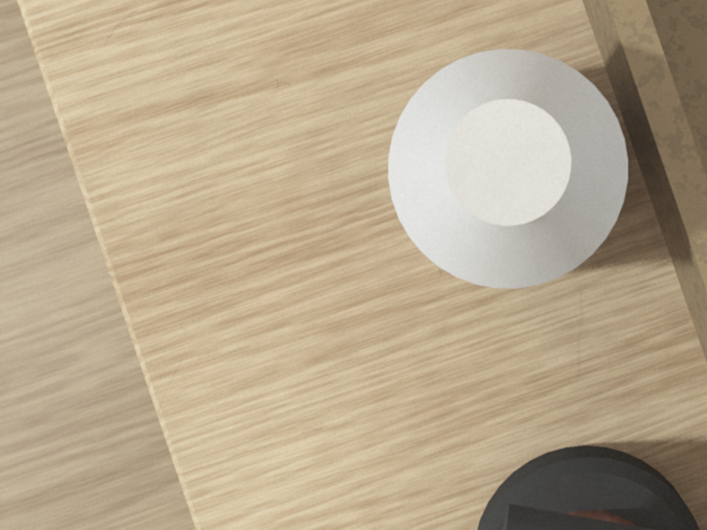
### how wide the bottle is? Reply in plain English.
Looks like 0.062 m.

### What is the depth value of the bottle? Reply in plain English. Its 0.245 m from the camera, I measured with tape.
That's 0.245 m.

